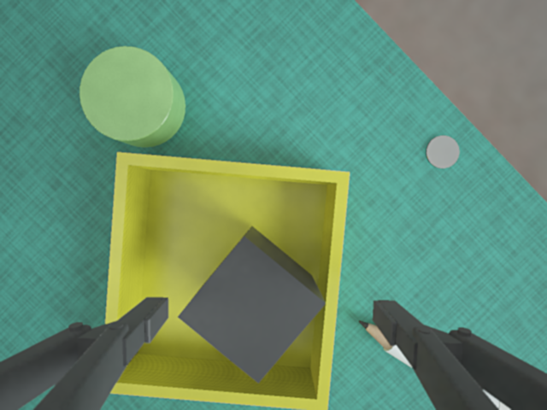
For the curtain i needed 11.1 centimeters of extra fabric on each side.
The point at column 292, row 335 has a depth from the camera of 16.1 centimeters.
